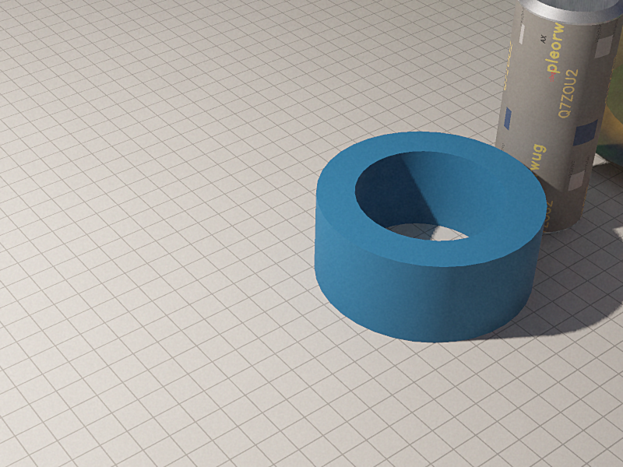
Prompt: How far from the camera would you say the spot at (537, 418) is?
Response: 49.2 centimeters

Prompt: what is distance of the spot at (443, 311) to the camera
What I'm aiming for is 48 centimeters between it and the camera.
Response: 51.7 centimeters

